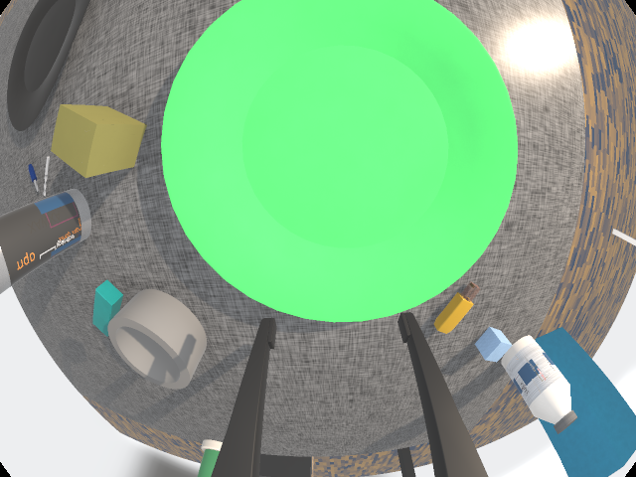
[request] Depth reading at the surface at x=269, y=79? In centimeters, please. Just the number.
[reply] 13.2
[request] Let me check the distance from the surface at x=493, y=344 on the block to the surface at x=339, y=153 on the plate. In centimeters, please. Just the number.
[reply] 24.7
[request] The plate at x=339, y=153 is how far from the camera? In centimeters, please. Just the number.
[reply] 15
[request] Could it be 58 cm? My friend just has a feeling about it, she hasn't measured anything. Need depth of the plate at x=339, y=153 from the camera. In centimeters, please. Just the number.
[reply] 15
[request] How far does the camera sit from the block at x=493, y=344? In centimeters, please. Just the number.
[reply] 19.4
